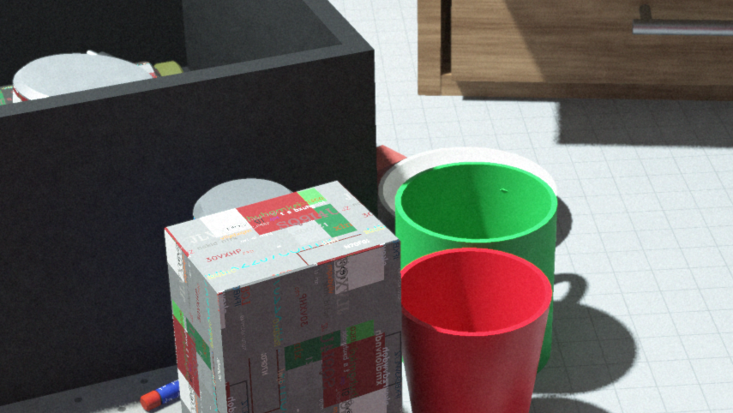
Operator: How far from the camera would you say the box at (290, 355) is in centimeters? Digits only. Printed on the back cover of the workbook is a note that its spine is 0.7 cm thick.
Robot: 73.6
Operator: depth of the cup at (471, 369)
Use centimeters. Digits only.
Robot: 78.2
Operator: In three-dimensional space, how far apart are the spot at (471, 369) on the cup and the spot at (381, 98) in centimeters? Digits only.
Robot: 44.2
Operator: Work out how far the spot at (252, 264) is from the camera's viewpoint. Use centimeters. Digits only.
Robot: 72
